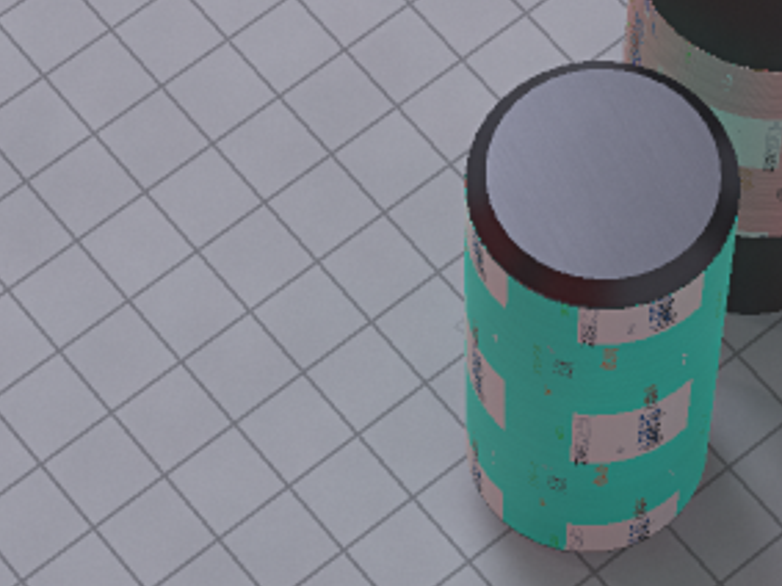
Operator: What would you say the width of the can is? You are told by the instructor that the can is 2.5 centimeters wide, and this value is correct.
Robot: 2.5 centimeters
